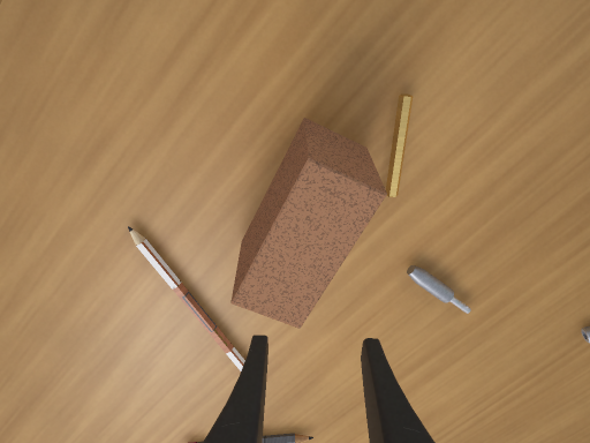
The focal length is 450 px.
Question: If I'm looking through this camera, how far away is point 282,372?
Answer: It's about 293 mm away.

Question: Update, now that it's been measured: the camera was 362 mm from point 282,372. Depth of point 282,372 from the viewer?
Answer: Based on your figure, 362 mm.

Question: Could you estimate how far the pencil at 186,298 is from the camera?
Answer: The camera is 315 mm from the pencil at 186,298.

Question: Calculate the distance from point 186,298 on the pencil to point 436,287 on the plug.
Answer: I get 172 mm.

